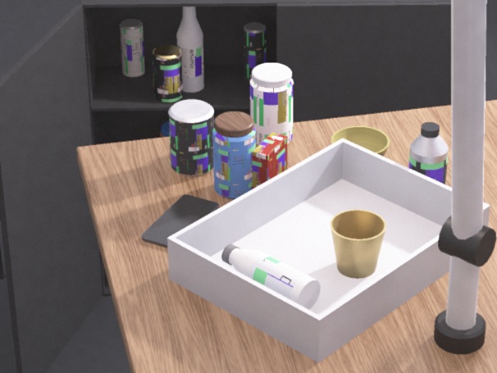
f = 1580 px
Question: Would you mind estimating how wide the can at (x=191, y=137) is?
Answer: ~0.07 metres

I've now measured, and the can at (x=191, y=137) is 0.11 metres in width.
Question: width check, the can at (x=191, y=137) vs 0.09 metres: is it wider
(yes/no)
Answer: yes

